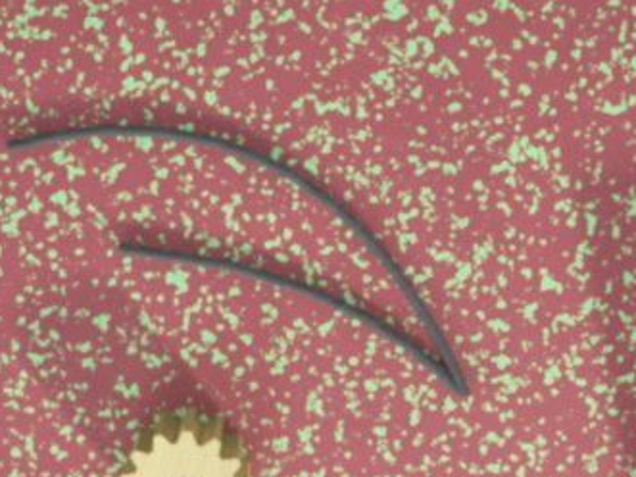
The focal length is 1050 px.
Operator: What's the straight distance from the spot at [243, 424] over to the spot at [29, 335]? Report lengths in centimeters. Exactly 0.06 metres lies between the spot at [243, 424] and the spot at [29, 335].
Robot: 6cm
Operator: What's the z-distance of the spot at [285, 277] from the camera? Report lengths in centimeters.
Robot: about 26.2cm
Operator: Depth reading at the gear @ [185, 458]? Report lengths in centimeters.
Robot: about 25.8cm
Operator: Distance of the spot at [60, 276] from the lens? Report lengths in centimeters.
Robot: about 26.2cm
